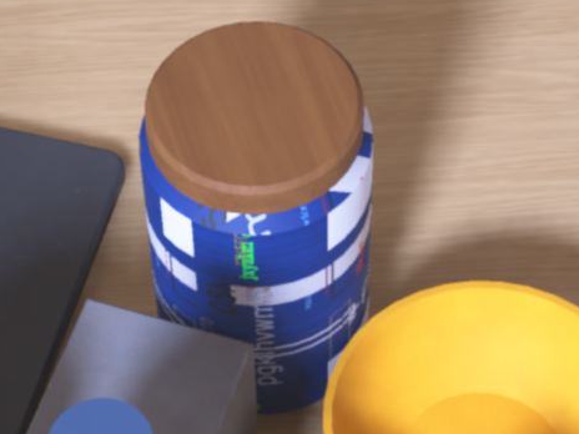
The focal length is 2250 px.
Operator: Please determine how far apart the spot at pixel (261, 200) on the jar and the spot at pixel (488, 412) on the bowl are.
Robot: about 6.1in
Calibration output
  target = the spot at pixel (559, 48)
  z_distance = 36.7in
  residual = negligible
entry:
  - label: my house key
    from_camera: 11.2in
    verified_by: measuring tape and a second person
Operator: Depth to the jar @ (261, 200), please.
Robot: about 28.4in
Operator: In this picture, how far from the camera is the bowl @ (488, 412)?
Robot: about 32.6in
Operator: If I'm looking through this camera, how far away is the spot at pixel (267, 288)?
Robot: about 29.8in
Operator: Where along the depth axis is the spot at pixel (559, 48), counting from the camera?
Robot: 36.7in
